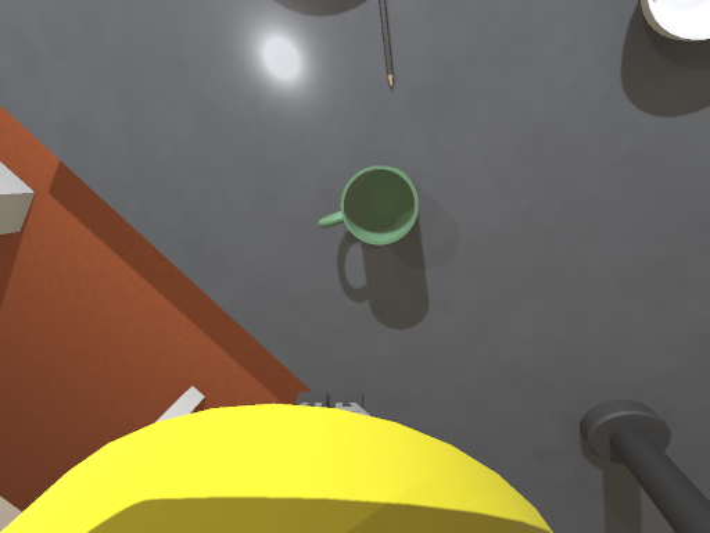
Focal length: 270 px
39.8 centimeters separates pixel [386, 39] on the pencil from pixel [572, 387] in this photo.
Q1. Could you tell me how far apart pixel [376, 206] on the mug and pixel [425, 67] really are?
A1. Straight line: 12.4 centimeters.

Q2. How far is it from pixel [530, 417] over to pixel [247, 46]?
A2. Straight line: 49.9 centimeters.

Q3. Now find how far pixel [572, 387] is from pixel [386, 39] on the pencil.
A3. Straight line: 39.8 centimeters.

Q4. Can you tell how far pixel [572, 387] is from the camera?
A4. The camera is 30.7 centimeters from pixel [572, 387].

